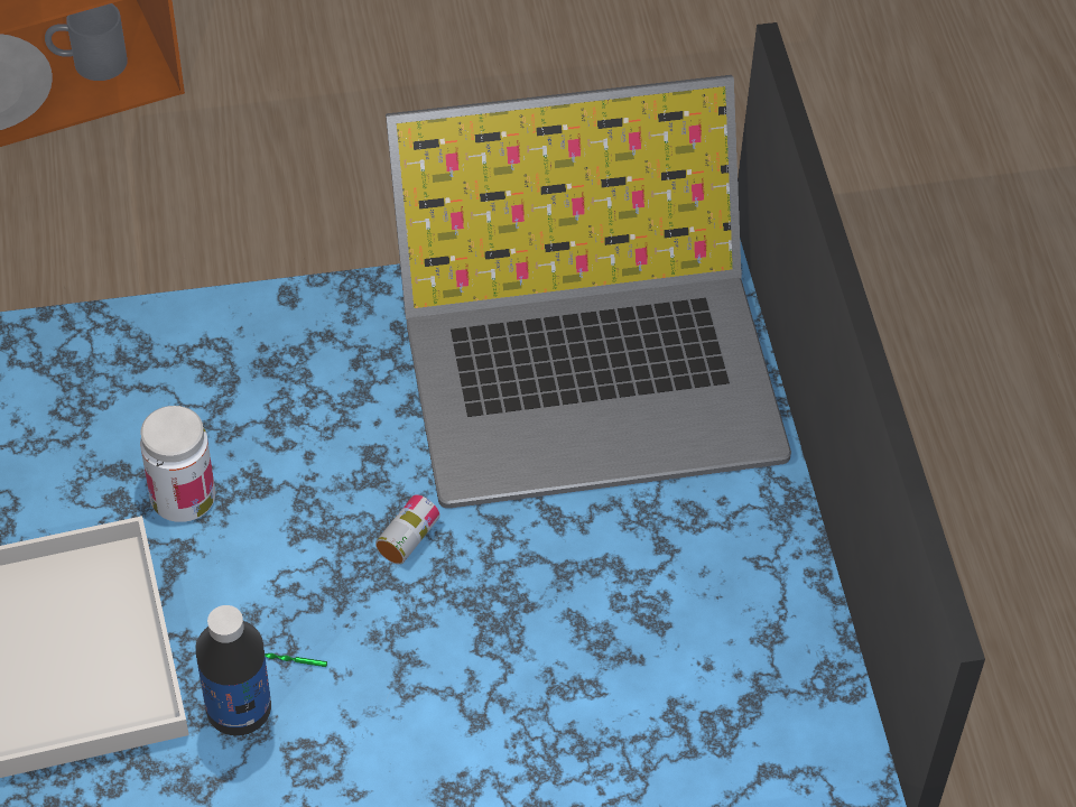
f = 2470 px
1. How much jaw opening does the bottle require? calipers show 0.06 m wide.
From what you told me, 0.06 m.
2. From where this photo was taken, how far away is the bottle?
That's 2.25 m.
